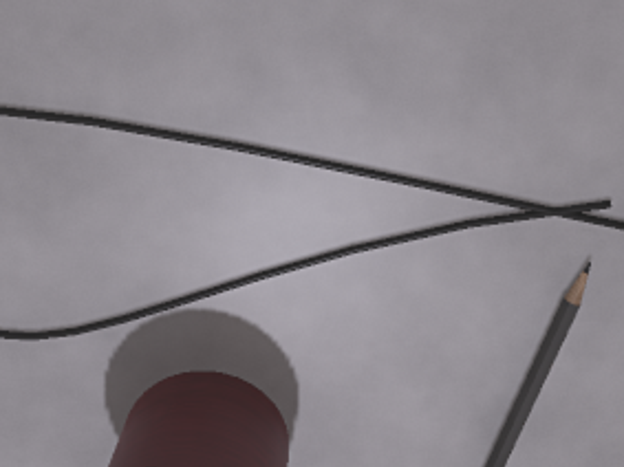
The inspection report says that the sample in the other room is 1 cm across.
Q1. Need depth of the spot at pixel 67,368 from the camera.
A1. About 46.6 cm

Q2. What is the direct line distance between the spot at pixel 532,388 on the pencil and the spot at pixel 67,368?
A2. About 23 cm

